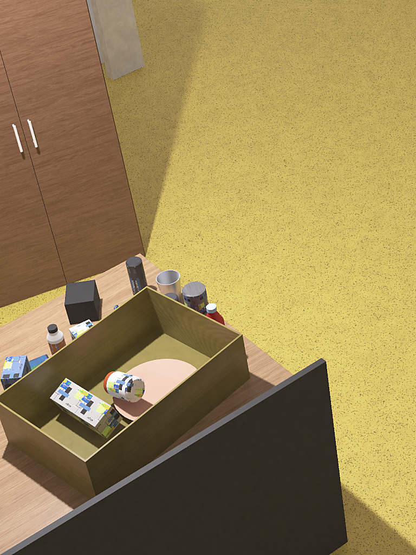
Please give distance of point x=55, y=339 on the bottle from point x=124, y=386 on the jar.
Approximately 0.36 m.

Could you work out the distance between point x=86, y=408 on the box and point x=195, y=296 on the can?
My estimate is 0.52 m.

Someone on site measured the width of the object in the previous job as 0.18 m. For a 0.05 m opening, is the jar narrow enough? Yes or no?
No.

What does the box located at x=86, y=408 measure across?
Maybe 0.08 m.

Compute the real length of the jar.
Roughly 0.12 m.

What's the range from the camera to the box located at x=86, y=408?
Its depth is about 3.25 m.

